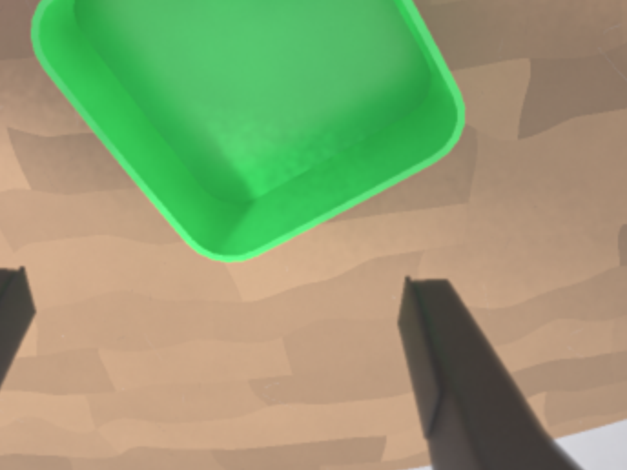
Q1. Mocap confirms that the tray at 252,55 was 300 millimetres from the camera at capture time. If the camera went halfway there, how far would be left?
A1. 150 millimetres

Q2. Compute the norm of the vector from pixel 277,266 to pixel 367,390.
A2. about 144 millimetres

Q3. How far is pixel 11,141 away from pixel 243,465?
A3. about 349 millimetres

